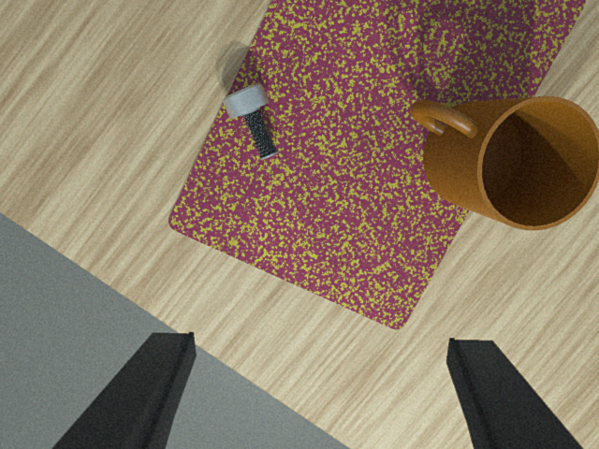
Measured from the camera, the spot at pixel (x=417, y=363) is 433 mm away.
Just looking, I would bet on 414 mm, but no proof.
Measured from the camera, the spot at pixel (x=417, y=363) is 433 mm away.
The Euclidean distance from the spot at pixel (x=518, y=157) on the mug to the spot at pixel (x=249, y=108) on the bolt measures 221 mm.
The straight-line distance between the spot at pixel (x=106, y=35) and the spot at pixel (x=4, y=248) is 792 mm.
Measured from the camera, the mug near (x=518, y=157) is 399 mm away.
